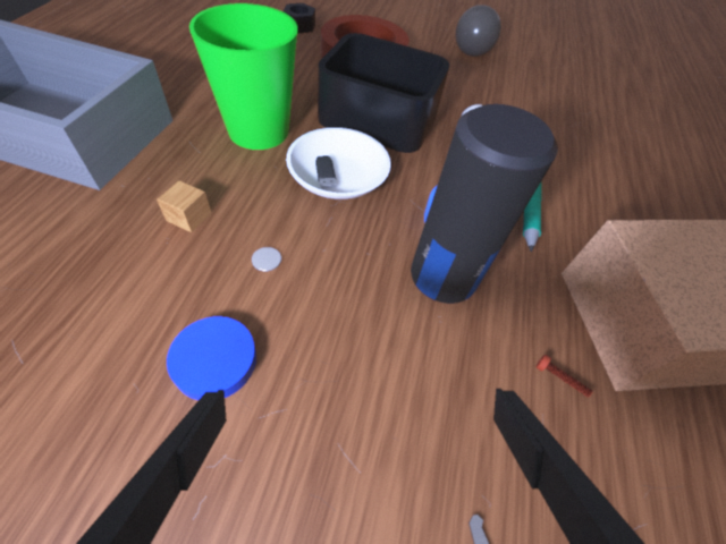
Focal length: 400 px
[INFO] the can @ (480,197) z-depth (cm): 21
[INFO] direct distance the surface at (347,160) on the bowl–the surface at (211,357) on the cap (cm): 22.1
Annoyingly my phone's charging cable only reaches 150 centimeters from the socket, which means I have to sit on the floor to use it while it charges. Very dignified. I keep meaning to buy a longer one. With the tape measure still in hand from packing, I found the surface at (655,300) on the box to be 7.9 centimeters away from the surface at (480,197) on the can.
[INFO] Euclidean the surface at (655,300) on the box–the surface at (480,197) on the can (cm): 7.9
